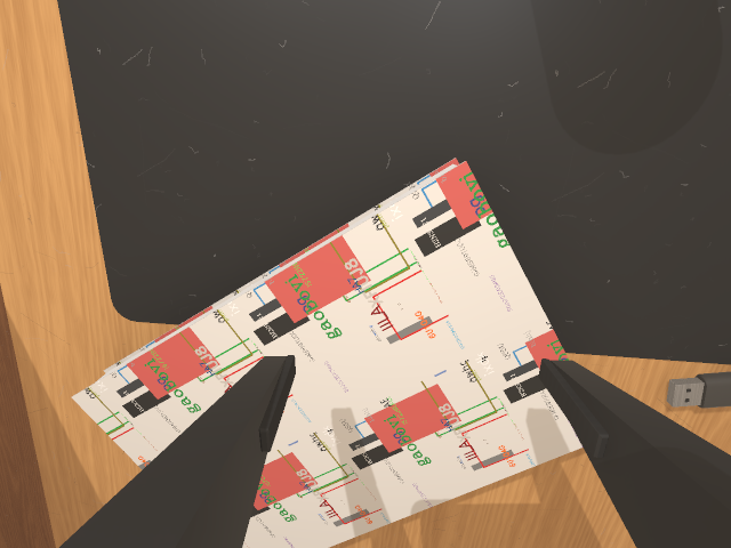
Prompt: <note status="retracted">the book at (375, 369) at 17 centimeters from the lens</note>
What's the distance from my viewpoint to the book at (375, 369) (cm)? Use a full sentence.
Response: Seen from the camera, the book at (375, 369) lies at a depth of 16 centimeters.

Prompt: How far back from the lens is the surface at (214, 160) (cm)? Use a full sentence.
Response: Seen from the camera, the surface at (214, 160) lies at a depth of 15.8 centimeters.

